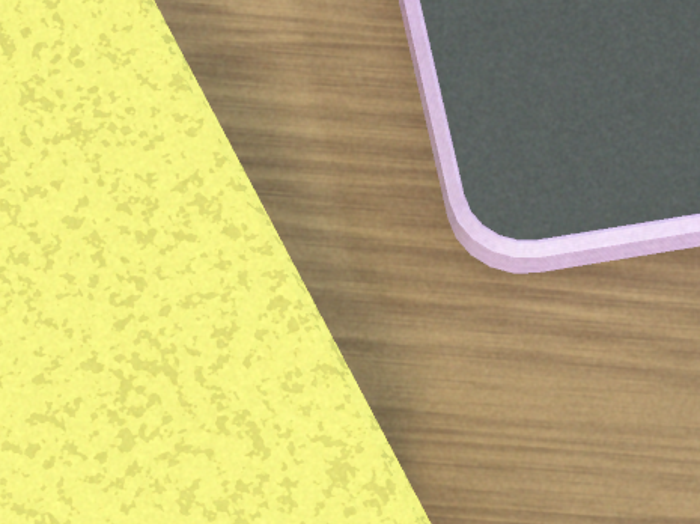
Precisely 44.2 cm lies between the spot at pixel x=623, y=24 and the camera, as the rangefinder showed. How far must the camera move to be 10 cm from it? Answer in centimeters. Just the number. 34.2
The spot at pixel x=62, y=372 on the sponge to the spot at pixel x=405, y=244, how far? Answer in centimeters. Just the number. 6.3
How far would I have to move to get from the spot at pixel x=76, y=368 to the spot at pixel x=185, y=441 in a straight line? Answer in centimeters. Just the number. 1.8
